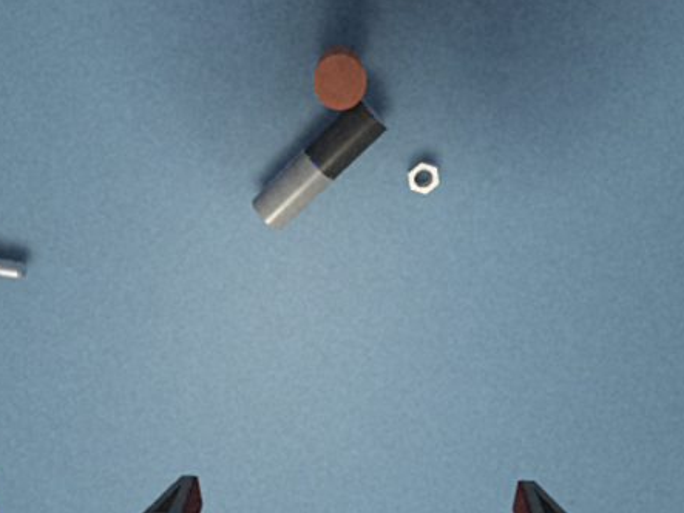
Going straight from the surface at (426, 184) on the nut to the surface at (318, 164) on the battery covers 0.04 m.
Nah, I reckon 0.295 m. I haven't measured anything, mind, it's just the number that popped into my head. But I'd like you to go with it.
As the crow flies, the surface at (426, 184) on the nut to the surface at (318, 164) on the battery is 0.04 m.
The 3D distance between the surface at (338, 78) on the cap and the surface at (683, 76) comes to 0.115 m.
